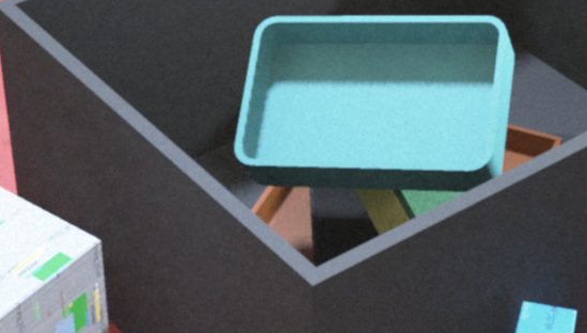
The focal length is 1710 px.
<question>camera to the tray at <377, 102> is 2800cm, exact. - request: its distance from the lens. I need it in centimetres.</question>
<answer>I think there's been a mix-up: it looks like 97.6cm, not 2800cm.</answer>
